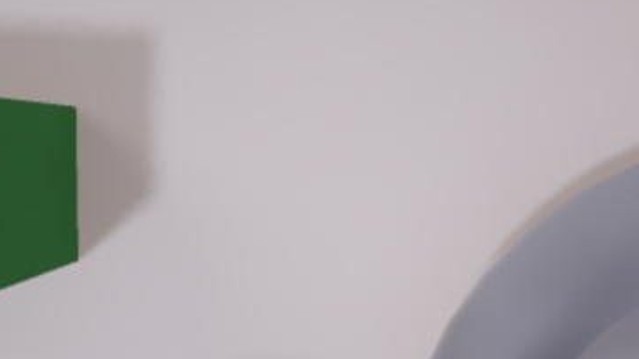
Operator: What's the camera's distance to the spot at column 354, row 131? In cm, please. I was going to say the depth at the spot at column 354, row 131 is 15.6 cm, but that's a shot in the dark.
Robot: 18.3 cm
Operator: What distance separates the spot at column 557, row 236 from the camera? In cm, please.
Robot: 16.1 cm
